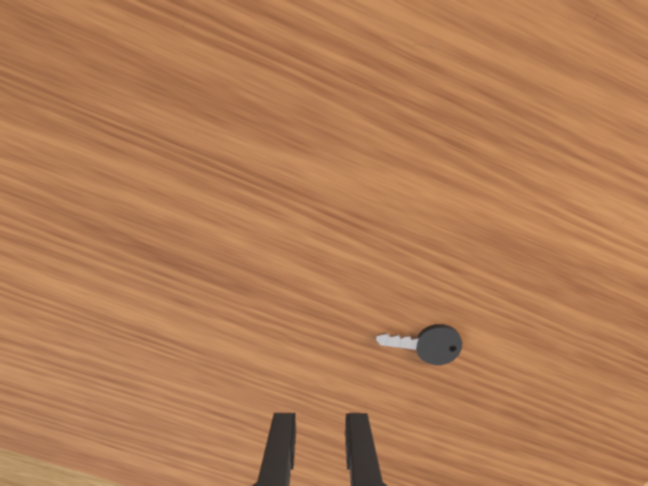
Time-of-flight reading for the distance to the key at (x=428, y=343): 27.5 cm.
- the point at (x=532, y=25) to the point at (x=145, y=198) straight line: 22.9 cm
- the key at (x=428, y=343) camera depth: 27.5 cm
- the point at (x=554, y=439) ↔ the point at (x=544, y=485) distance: 4.8 cm
